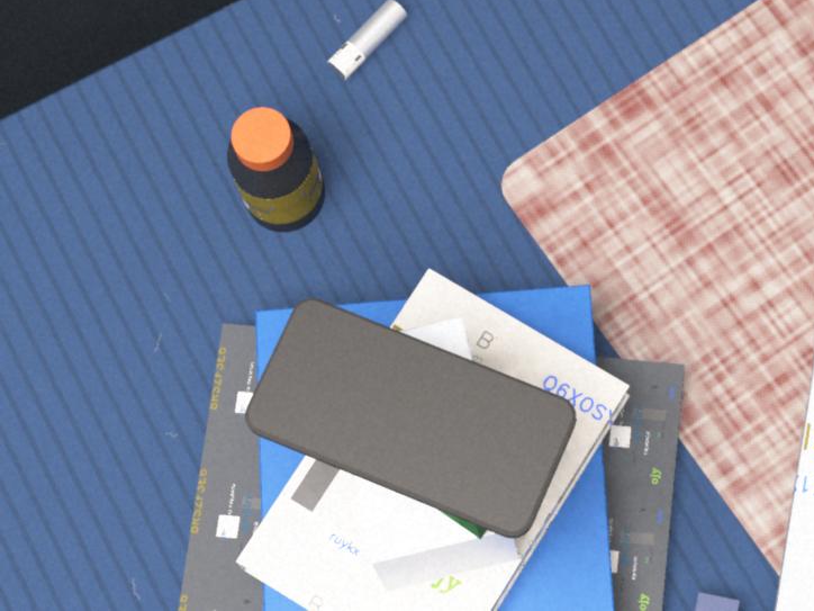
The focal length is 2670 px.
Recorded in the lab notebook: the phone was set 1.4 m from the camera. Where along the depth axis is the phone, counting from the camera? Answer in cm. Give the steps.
Distance ≈ 140.0 cm (given)
Answer: 140.0 cm
